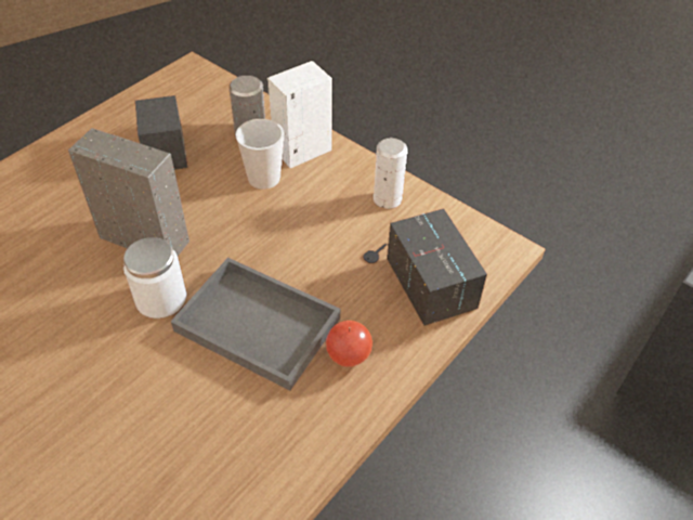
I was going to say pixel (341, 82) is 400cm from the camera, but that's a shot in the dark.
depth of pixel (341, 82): 316cm
